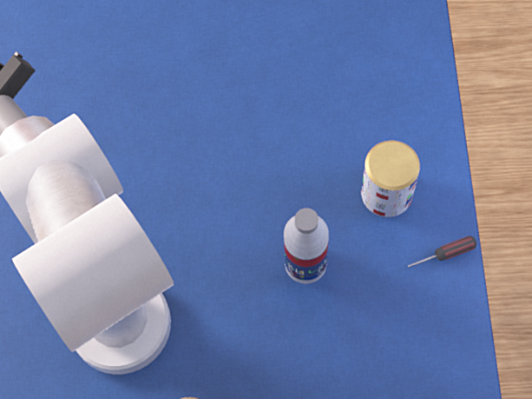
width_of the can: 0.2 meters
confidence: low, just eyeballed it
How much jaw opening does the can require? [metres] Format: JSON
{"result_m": 0.07}
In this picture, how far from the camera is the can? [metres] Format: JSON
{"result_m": 1.42}
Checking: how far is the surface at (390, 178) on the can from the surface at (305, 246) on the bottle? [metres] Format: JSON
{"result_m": 0.16}
